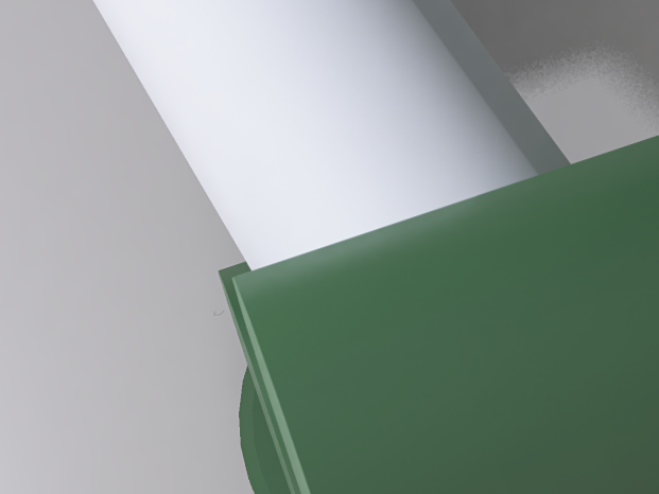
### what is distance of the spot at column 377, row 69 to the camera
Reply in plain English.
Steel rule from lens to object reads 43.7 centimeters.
Relative to the camera, the spot at column 377, row 69 sits at a depth of 43.7 centimeters.

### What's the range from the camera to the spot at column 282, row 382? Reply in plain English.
The z-distance from the camera to the spot at column 282, row 382 is 38.4 centimeters.

